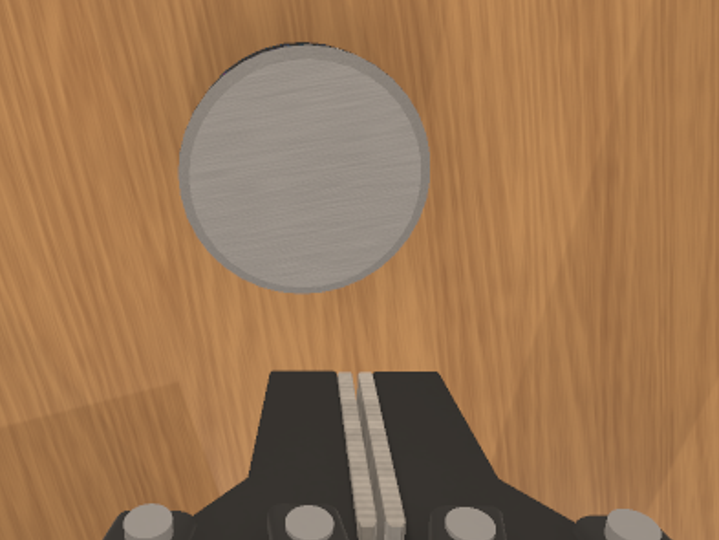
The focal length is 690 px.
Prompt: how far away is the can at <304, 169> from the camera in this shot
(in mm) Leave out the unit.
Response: 228

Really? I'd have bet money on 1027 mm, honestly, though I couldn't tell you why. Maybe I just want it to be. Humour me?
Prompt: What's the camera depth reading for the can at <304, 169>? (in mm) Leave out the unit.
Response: 228

